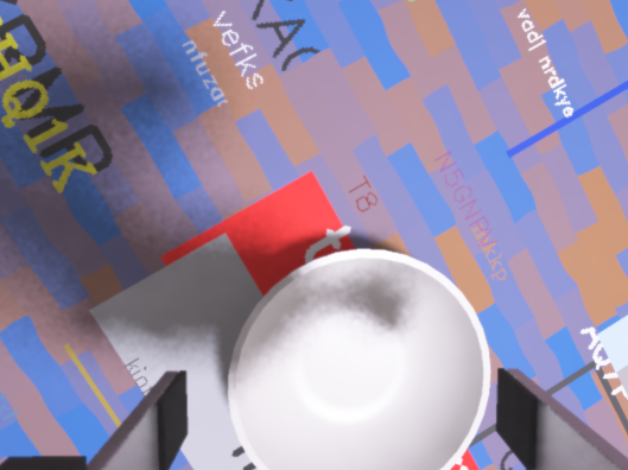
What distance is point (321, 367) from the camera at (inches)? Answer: 7.3 inches
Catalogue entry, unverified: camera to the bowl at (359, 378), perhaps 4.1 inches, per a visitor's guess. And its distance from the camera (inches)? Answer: 7.4 inches
